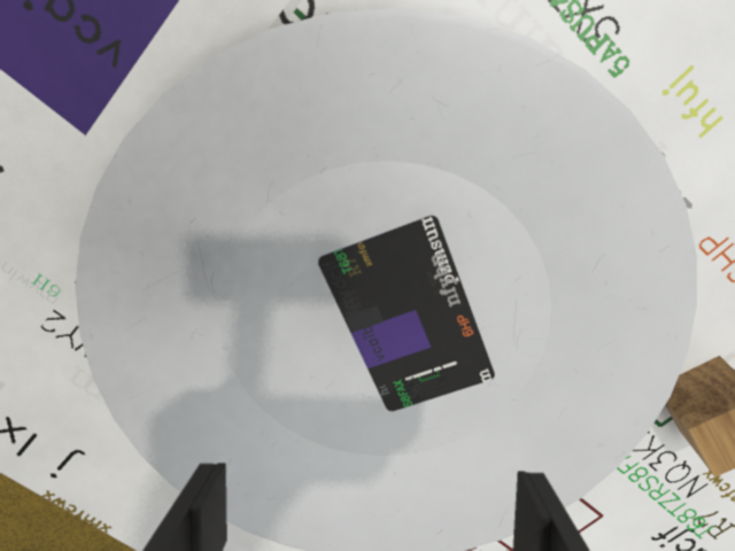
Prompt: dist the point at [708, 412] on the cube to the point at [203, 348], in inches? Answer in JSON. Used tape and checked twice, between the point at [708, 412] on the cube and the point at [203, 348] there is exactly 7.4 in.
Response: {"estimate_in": 7.4}

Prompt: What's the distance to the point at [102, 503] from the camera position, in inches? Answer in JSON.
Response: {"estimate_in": 10.2}

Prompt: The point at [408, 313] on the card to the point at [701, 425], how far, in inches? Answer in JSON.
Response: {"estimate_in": 4.4}

